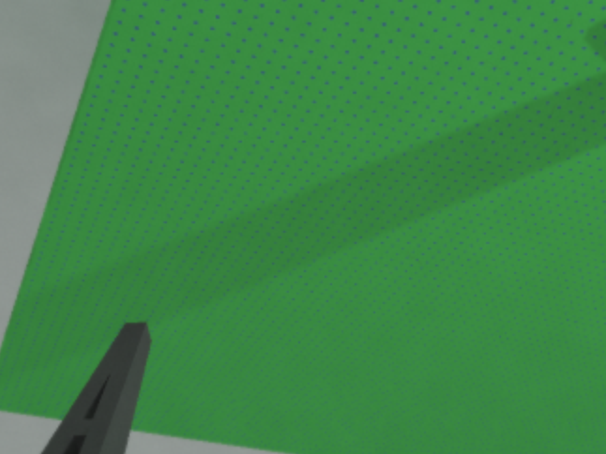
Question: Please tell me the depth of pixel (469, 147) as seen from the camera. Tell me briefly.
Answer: Its depth is about 47.9 cm.

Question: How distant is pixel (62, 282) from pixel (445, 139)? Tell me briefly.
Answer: The distance is about 33.2 cm.

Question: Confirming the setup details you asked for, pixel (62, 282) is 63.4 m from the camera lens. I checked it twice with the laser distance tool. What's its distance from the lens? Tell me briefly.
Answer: That 63.4 m doesn't fit this picture. I'd estimate 63.4 cm.

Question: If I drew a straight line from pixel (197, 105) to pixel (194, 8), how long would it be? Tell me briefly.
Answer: The distance is about 7.3 cm.

